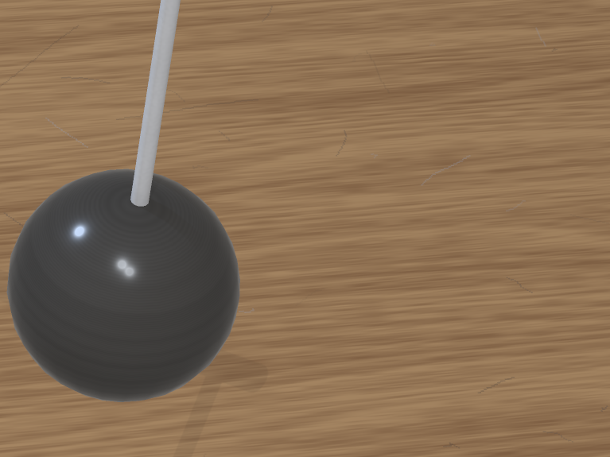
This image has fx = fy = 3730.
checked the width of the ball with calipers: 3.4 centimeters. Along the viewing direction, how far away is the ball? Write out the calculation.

True size ≈ 3.4 cm (your figure)
Edge pixels: (10, 310), (236, 260)
Apparent size = √((236 − 10)² + (310 − 260)²) = 231 px
Depth = focal length × true size ÷ apparent size = 3730 × 3.4 ÷ 231 = 54.9 cm
